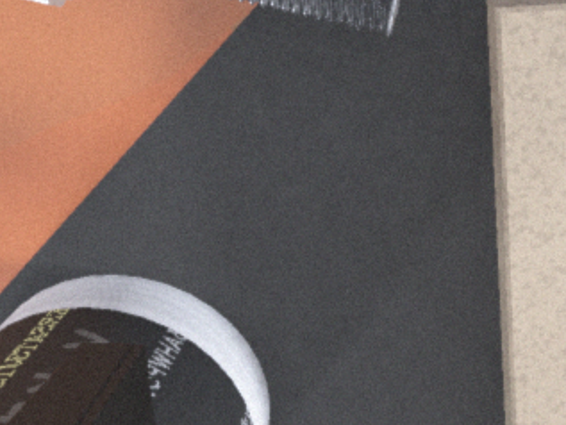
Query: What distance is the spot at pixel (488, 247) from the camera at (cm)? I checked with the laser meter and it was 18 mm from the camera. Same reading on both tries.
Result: About 18 cm, going by the photo. Is 18 mm a typo?
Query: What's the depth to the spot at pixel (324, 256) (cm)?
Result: 18.8 cm
